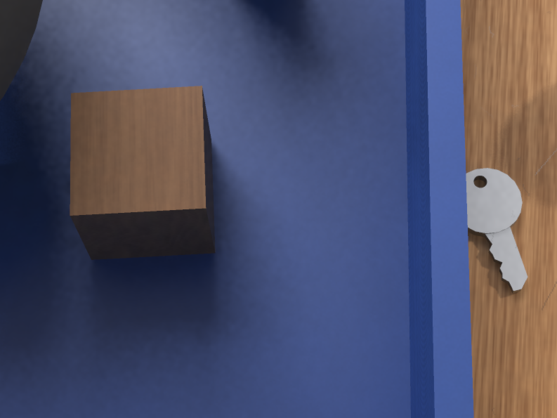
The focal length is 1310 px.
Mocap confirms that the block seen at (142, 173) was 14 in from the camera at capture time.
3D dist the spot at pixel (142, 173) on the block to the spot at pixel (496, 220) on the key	4 in
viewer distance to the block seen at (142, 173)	14 in
